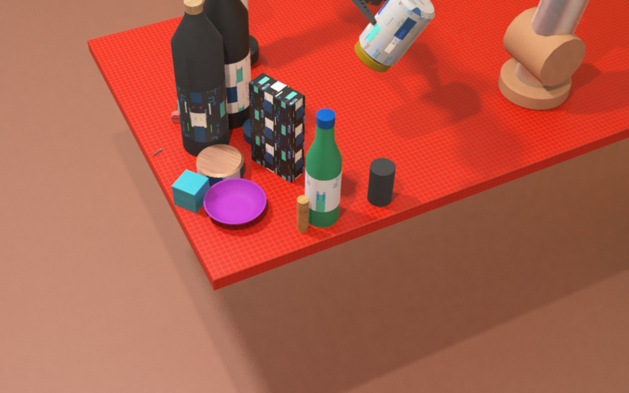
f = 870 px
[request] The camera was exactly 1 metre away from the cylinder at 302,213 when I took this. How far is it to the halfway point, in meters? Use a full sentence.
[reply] It works out to 0.5 metres.
